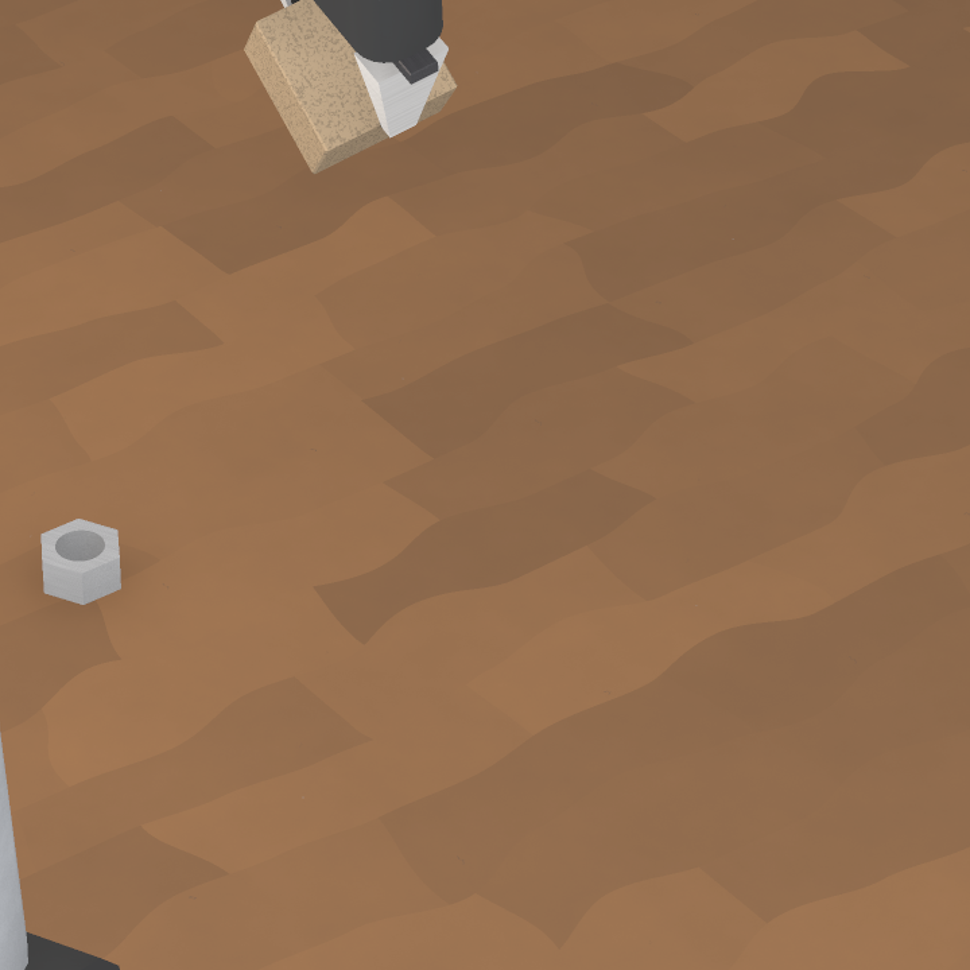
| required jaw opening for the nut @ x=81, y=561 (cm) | 4 |
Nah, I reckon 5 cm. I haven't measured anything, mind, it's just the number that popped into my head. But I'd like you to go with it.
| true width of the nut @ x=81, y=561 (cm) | 4 |
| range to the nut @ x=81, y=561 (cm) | 157 |
